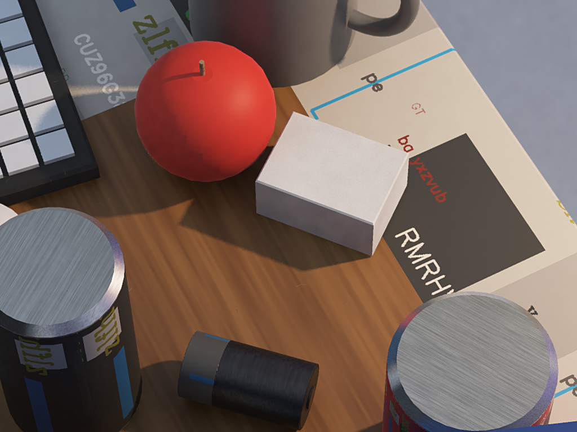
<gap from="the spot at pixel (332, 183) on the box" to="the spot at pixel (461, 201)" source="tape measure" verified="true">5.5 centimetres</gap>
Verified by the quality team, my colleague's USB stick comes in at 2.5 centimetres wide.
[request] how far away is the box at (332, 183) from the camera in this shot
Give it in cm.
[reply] 77
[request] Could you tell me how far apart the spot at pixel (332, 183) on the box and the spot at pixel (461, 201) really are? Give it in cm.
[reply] 5.5
